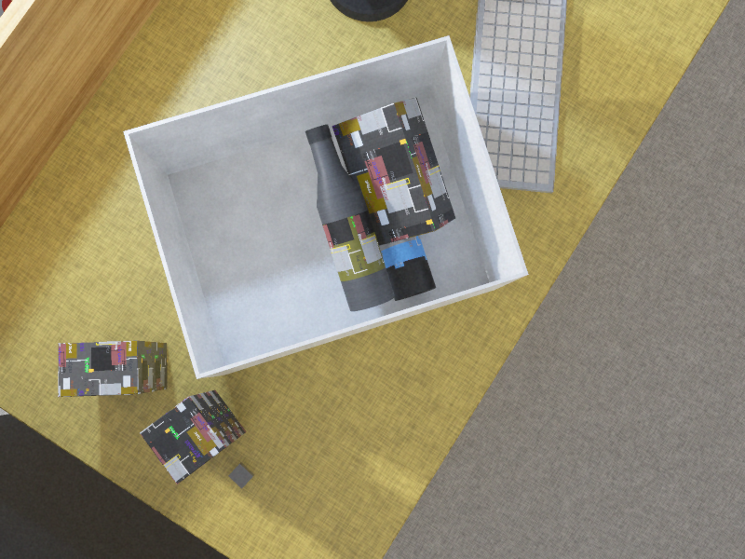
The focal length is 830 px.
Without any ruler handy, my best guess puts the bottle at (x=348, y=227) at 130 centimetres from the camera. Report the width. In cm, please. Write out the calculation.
Distance from the camera ~ 102.7 cm
Opposite edges: (323, 224), (367, 209)
Size in pixels = sqrt((367 - 323)**2 + (224 - 209)**2) = 46 px
Actual size = distance from the camera * size in pixels / focal length = 102.7 * 46 / 830 = 5.7 cm
